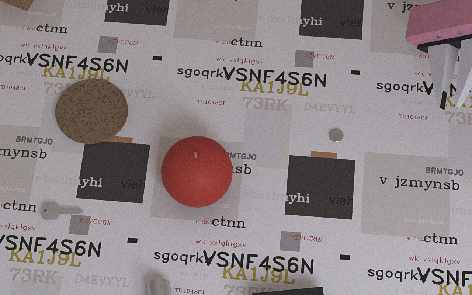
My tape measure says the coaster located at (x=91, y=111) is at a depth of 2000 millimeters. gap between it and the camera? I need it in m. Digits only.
2
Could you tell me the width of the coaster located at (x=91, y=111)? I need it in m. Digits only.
0.11
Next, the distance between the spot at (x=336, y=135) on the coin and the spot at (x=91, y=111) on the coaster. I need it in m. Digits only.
0.37
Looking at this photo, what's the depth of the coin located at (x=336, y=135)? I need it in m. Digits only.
1.98
